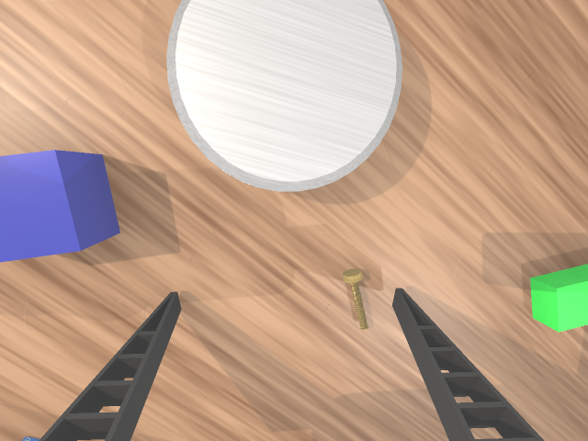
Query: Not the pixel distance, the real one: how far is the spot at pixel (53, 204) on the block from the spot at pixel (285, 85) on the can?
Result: 9.1 cm
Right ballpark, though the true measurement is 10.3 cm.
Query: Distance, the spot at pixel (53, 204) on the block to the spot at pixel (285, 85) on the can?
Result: 10.3 cm
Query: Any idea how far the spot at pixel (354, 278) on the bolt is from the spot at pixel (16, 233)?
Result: 15.3 cm
